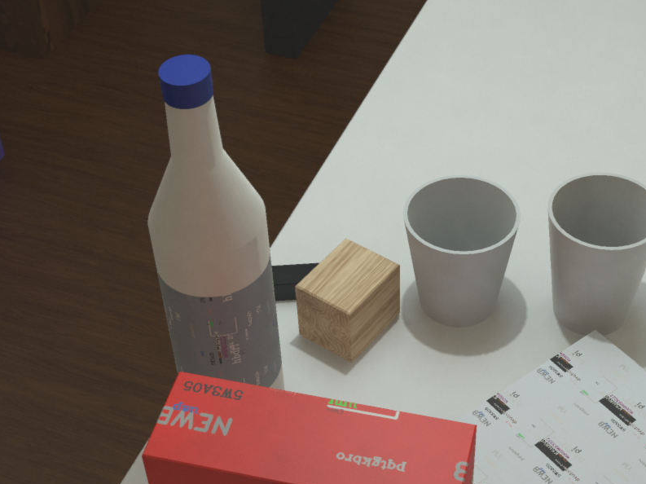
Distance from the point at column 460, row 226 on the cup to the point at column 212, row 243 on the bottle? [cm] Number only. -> 27.7
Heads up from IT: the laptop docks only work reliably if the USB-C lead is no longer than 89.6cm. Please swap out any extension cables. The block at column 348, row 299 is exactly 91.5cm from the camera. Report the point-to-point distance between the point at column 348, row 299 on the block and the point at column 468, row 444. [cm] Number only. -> 28.6
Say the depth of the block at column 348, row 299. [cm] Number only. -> 91.5
